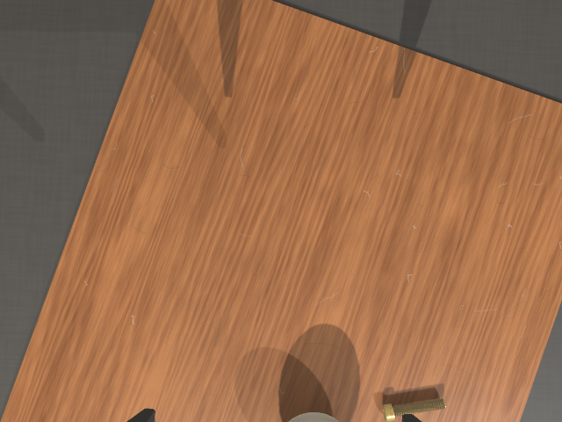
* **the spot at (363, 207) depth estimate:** 24cm
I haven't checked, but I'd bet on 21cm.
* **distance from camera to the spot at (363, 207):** 24cm
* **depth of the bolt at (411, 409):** 24cm
